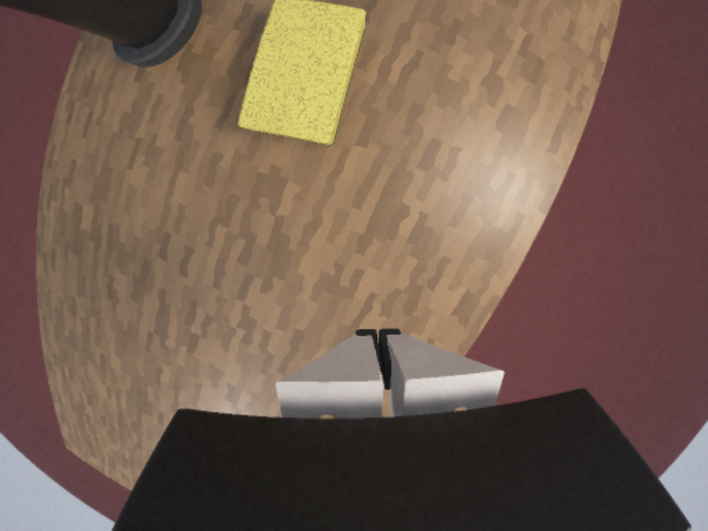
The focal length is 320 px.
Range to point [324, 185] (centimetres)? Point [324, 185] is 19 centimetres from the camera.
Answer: 19 centimetres.
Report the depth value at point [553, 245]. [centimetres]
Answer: Approximately 87.9 centimetres.
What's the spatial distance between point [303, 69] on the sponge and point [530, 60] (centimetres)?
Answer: Approximately 14.8 centimetres.
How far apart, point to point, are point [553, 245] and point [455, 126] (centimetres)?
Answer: Approximately 90.4 centimetres.
